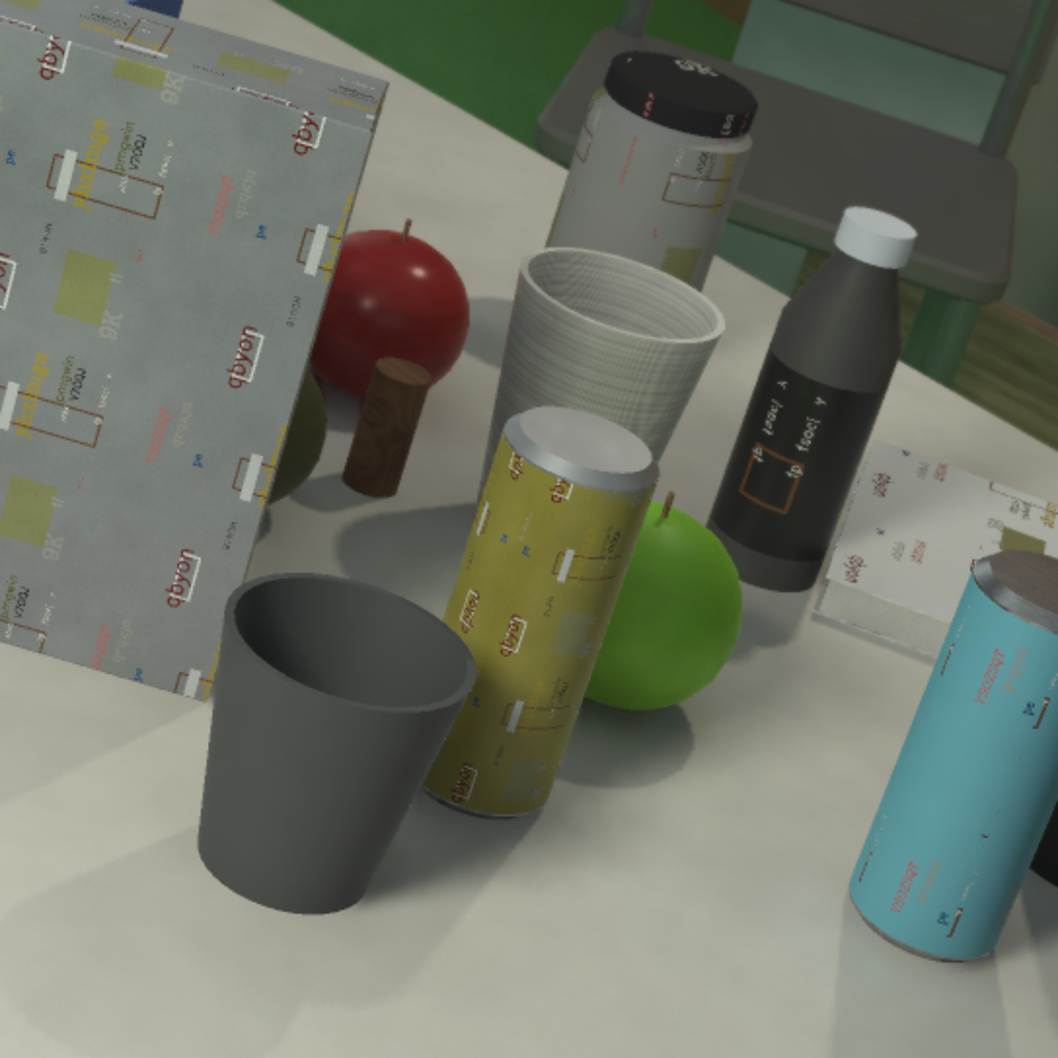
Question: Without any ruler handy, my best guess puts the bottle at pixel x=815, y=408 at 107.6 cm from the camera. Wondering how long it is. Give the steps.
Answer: Distance ~ 120.5 cm
Endpoints: (748, 584), (885, 212)
Apparent span = sqrt((885 - 748)**2 + (584 - 212)**2) = 396 px
Focal length ~ 2960 px
Real span = distance * apparent span / focal length = 120.5 * 396 / 2960 = 16.1 cm
